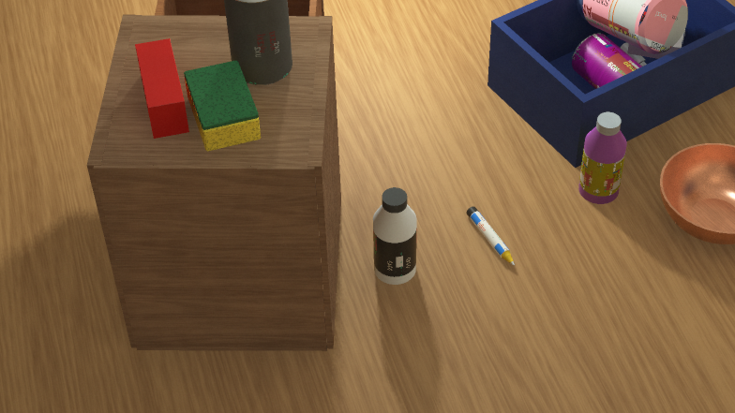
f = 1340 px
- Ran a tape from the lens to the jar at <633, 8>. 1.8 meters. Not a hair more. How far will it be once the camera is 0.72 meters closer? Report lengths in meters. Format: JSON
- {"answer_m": 1.08}
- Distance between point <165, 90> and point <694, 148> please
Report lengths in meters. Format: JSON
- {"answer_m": 0.73}
